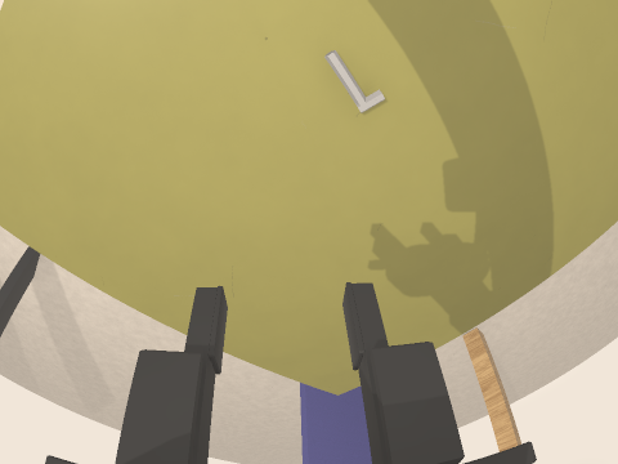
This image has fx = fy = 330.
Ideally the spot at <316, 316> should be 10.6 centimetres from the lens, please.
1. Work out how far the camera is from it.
Approximately 37.9 centimetres
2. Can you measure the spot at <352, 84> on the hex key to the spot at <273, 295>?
Approximately 23 centimetres
